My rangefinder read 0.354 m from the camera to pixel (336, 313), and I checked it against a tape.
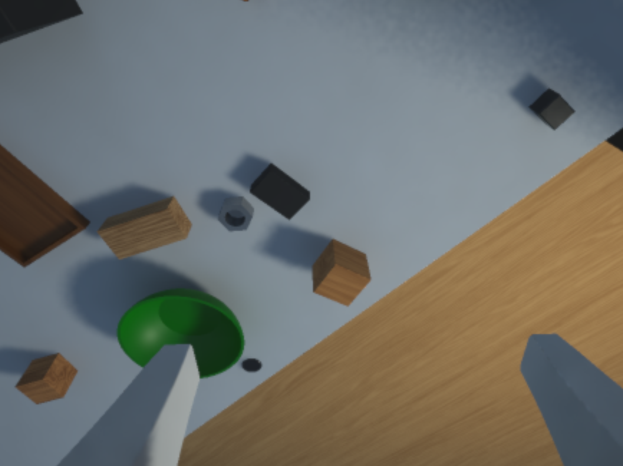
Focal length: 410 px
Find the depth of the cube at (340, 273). 0.287 m
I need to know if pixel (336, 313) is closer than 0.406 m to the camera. yes
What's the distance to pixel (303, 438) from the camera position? 1.591 m
